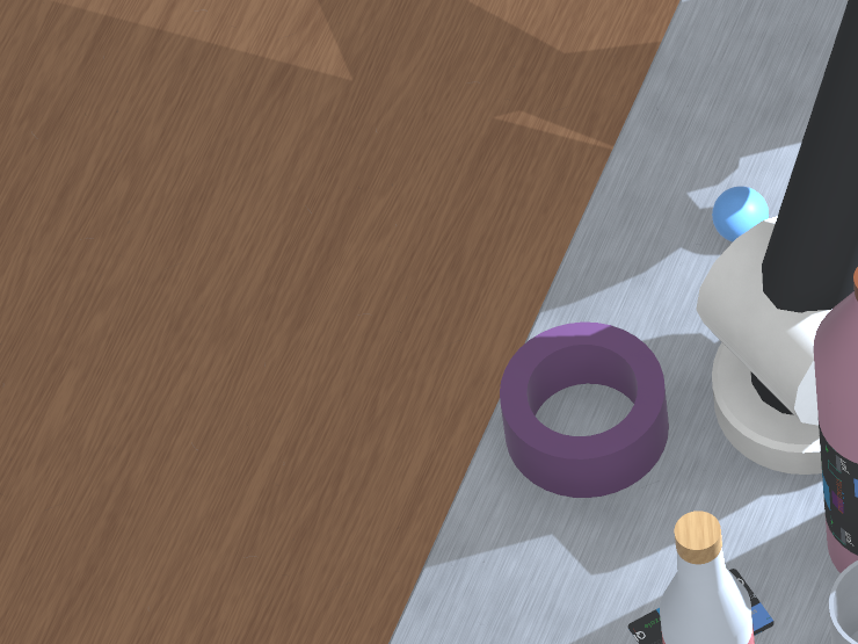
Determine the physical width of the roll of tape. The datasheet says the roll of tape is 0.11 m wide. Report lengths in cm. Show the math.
Physical size = 11.0 cm (from the question)
Answer: 11.0 cm
